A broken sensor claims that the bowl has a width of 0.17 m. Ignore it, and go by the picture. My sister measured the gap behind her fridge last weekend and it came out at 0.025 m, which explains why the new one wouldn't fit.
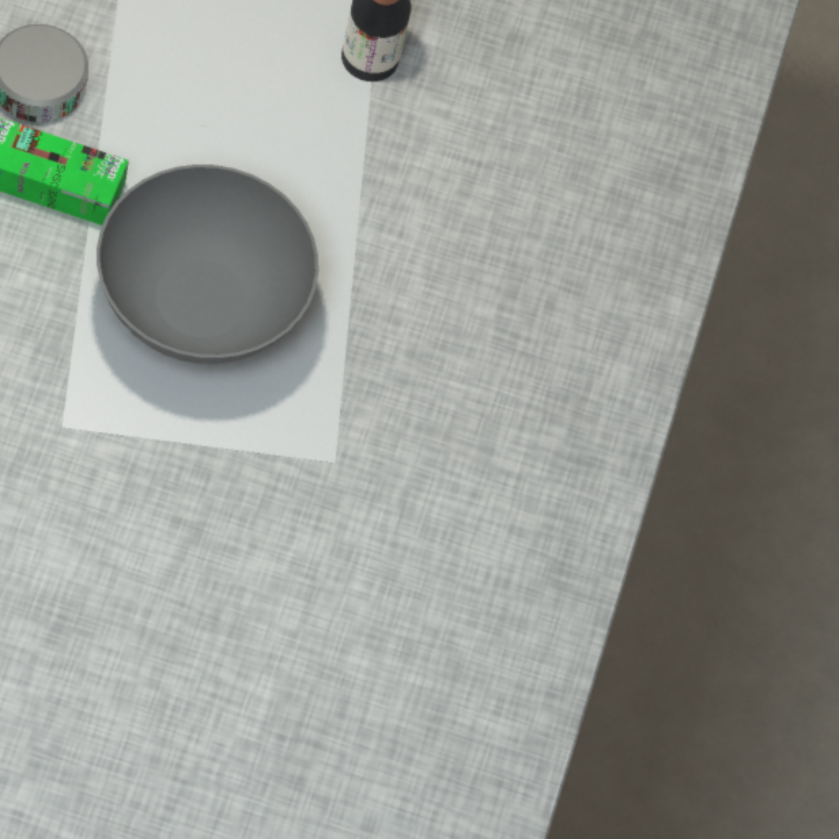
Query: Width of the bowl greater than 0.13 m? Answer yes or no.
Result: yes
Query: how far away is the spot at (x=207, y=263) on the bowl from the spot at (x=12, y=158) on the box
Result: ~0.19 m
